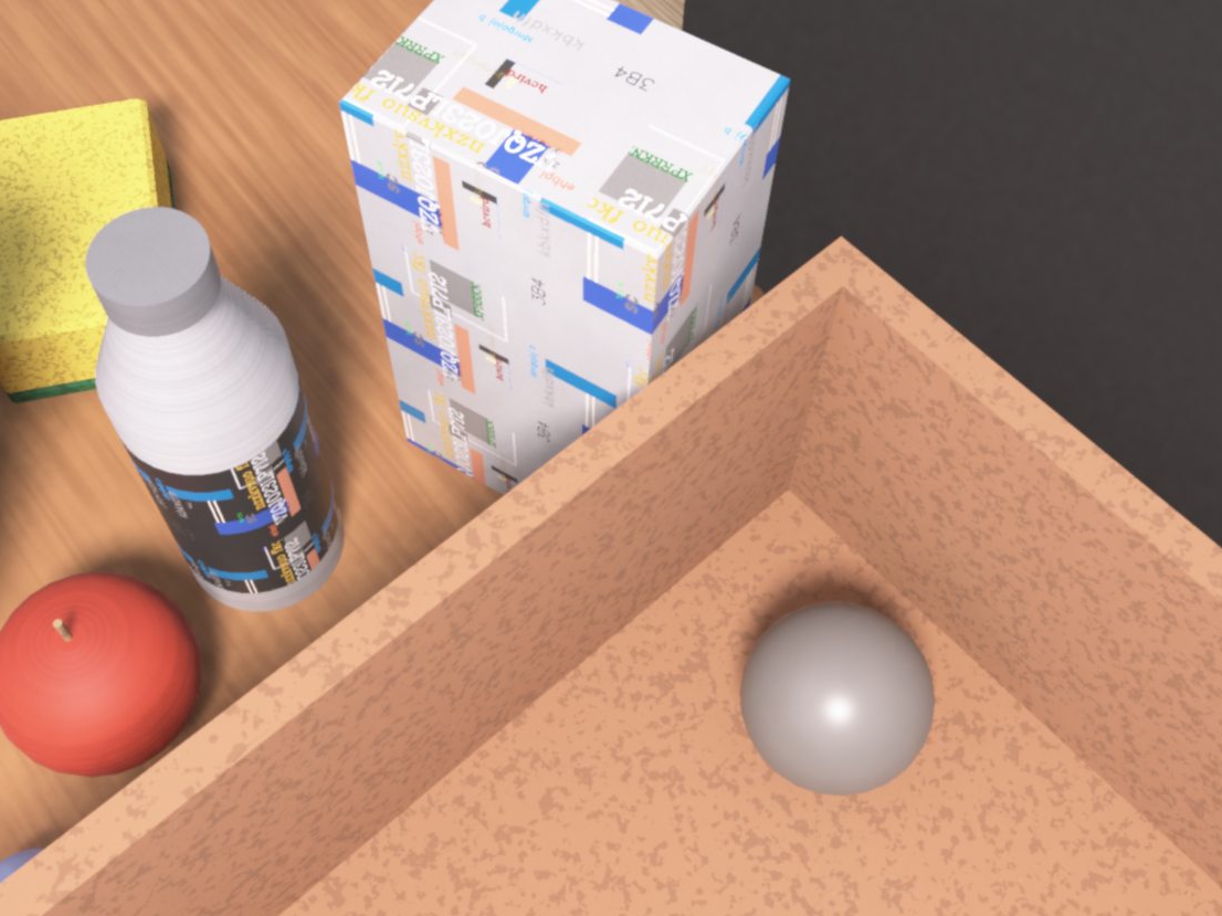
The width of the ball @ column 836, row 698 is 55 mm.
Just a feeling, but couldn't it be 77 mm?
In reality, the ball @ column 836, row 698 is 55 mm wide.
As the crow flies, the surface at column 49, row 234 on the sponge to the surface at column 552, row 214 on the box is 237 mm.
